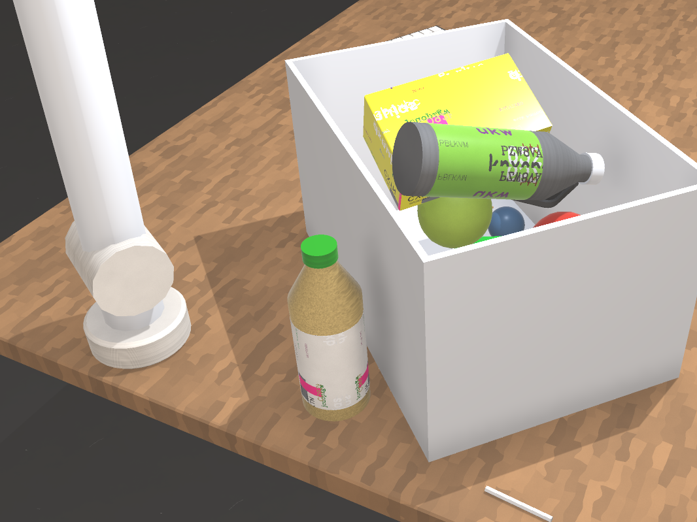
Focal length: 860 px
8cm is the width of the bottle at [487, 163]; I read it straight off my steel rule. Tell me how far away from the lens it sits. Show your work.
Real span ≈ 8.0 cm, as given
Endpoints: (496, 199), (500, 128)
Span in pixels = √((500 - 496)² + (199 - 128)²) = 71 px
Distance = focal length × real span / span in pixels = 860 × 8.0 / 71 = 96.9 cm
